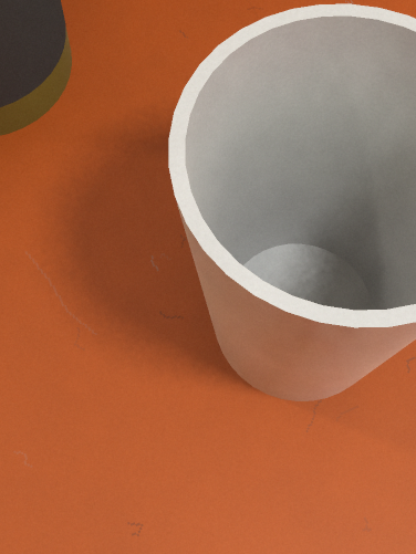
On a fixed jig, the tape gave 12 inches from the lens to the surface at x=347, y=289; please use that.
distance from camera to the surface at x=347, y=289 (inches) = 12
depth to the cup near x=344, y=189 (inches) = 11
